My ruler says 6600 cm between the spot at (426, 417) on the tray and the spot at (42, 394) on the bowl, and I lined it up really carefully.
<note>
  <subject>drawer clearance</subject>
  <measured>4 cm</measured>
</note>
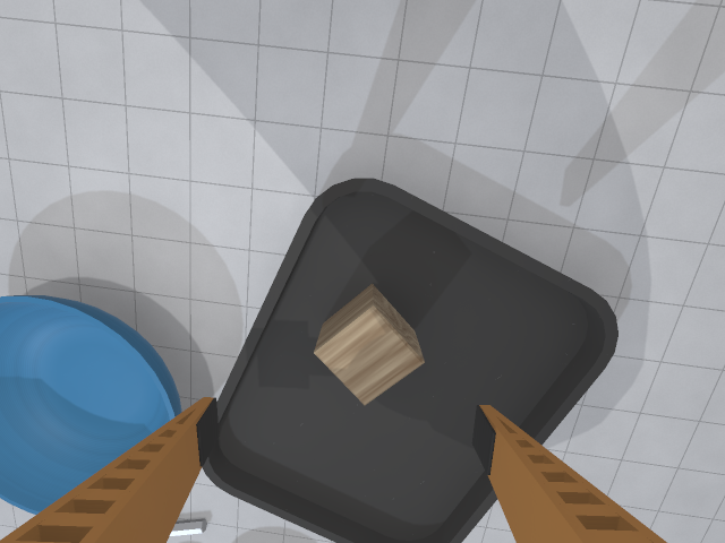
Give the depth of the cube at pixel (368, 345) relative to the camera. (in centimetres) 15.2 cm
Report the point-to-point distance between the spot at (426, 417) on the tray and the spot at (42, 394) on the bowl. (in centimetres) 6600 cm can't be right. It looks like about 24 cm.
